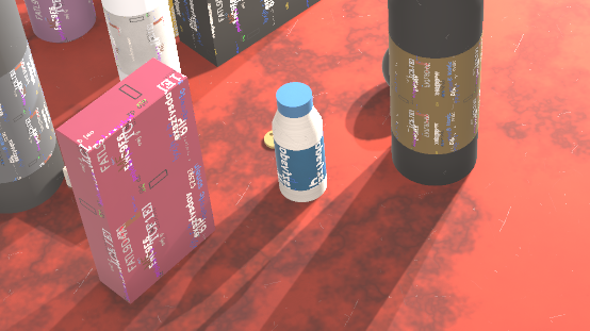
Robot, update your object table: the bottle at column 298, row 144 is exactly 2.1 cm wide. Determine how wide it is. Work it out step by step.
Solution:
Physical span = 2.1 cm (given)
So the width is 2.1 cm.
